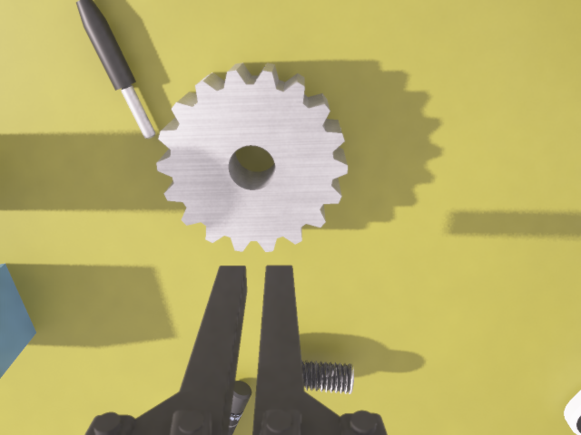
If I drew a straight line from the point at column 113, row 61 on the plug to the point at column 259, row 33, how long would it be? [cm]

approx 4.6cm

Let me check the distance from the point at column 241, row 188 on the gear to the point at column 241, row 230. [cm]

Around 1.5cm.

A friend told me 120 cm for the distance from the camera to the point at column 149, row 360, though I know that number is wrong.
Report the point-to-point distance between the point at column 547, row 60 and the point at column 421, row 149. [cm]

It's about 4.7cm.

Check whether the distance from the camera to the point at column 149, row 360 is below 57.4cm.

Yes.

